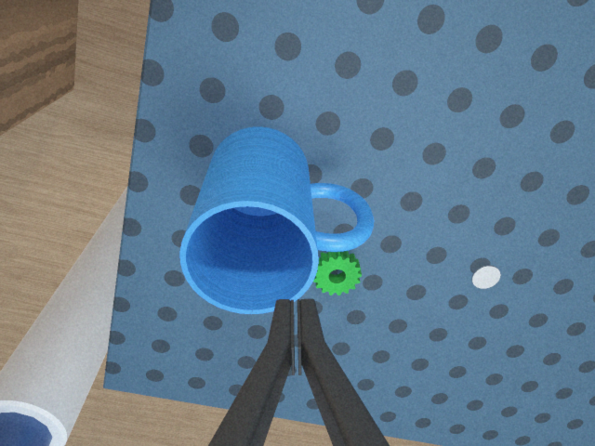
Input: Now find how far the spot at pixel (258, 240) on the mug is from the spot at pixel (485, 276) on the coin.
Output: 0.198 m.
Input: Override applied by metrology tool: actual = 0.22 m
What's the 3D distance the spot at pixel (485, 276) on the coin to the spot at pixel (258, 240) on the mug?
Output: 0.22 m.
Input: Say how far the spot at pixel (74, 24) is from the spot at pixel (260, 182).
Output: 1.107 m.
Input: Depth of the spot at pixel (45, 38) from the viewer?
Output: 0.981 m.
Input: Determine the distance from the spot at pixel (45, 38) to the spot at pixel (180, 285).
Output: 0.848 m.
